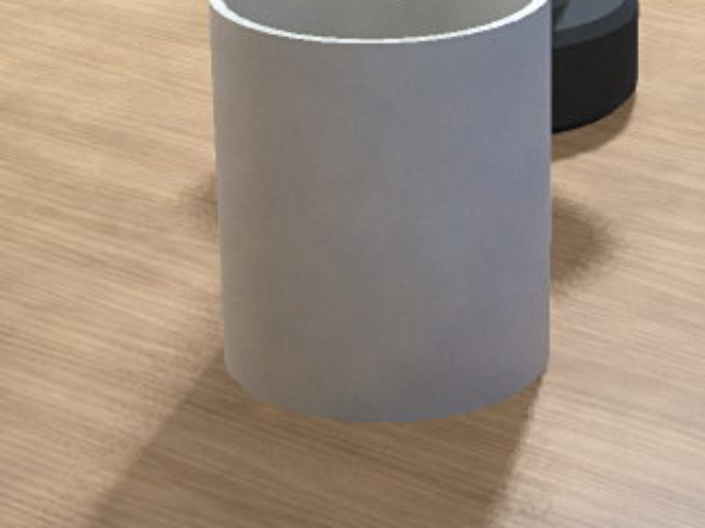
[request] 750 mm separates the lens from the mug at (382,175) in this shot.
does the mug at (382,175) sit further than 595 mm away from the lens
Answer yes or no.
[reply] yes
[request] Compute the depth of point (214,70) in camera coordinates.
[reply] 777 mm
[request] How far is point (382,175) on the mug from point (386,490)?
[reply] 85 mm
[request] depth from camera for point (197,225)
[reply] 915 mm
